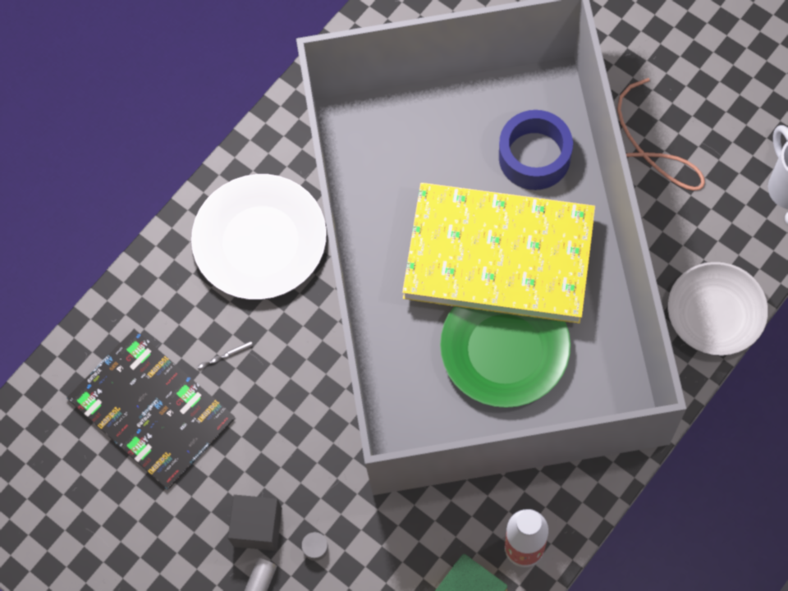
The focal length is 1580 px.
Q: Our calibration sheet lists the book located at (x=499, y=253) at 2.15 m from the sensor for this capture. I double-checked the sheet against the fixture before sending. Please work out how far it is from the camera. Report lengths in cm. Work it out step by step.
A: Depth = 215.0 cm (as stated)
Answer: 215.0 cm
